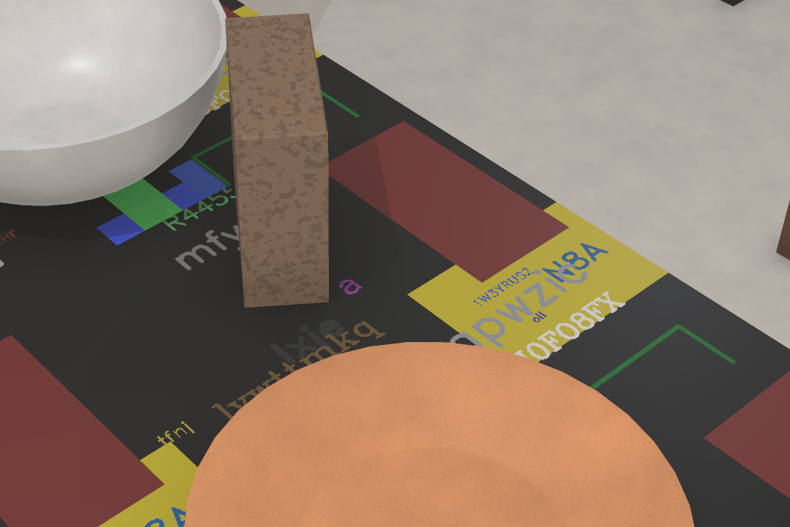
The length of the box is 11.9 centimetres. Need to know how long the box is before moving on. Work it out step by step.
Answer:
True size = 11.9 cm (your figure)
There's nothing to calculate: the length is 11.9 cm.
